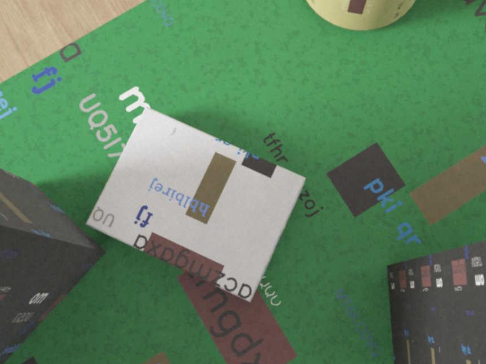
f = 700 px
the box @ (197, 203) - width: 9.5 centimeters.
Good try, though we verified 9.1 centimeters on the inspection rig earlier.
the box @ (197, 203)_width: 9.1 centimeters.
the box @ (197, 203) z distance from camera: 35.4 centimeters.
